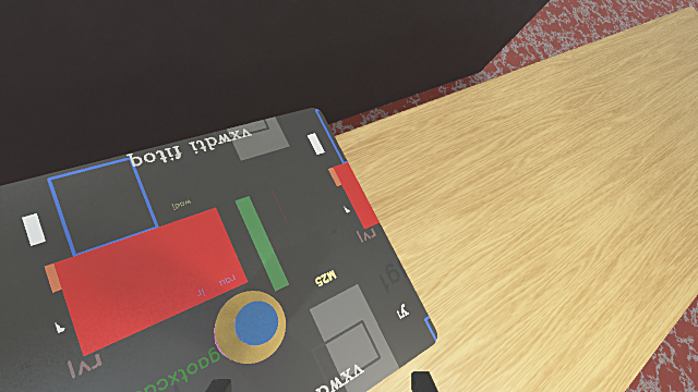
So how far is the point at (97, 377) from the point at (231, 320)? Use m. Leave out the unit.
0.167
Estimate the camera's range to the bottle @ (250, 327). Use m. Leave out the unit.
0.259
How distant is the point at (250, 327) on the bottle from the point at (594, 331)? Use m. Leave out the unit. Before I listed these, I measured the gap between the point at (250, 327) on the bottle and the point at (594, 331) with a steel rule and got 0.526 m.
0.526
